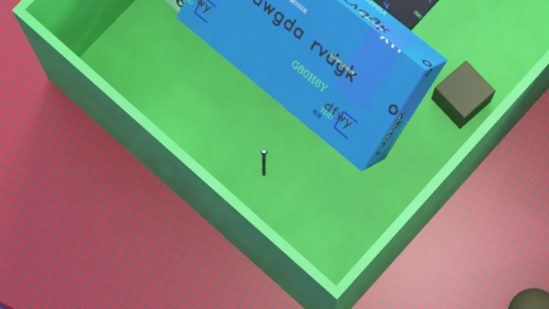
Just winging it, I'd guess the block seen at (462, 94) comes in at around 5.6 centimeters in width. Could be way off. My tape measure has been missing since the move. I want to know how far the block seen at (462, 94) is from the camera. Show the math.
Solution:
Physical size ≈ 4.2 cm
Edge pixels: (444, 112), (481, 77)
Size in pixels = √((481 - 444)² + (112 - 77)²) = 51 px
Focal length ≈ 1560 px
Depth = focal length · physical size / size in pixels = 1560 · 4.2 / 51 = 128.5 cm
